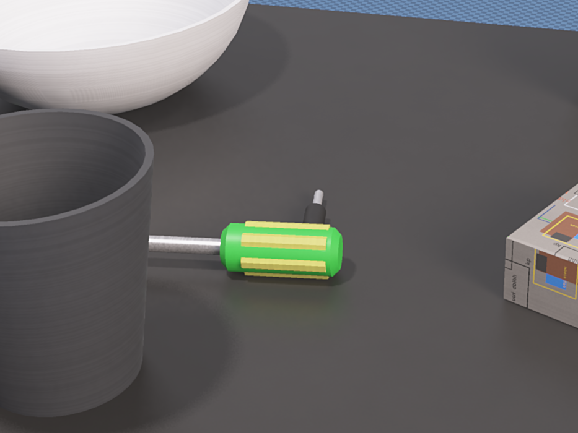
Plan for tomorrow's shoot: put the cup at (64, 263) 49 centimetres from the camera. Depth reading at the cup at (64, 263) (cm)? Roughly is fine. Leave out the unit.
44
